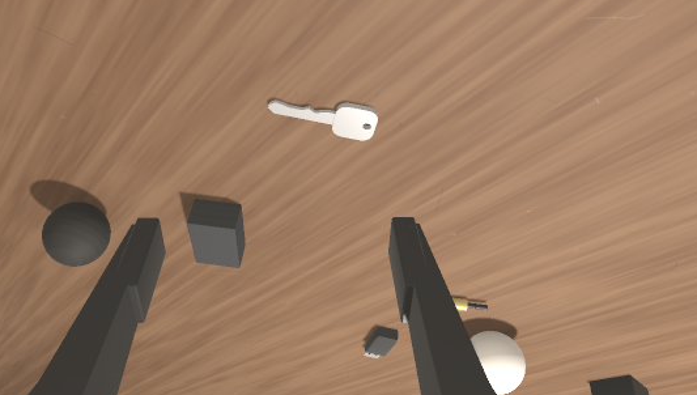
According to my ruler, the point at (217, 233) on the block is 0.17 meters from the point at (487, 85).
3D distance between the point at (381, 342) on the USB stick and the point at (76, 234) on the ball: 0.24 meters.
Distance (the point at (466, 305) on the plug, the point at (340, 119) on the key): 0.18 meters.
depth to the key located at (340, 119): 0.26 meters.
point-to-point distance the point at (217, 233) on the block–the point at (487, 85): 0.17 meters.
